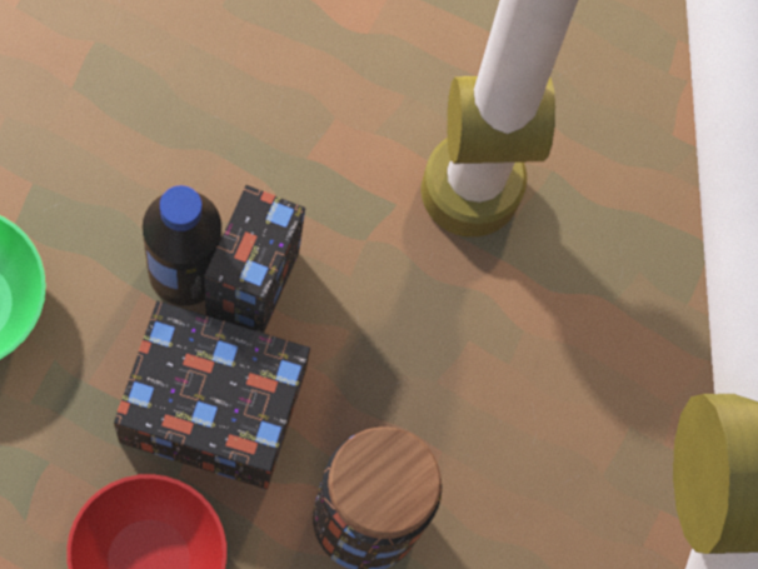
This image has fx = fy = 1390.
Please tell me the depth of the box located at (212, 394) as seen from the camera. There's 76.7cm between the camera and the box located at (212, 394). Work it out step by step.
Depth = 76.7 cm (from the question)
No estimate is needed, so the answer is 76.7 cm.
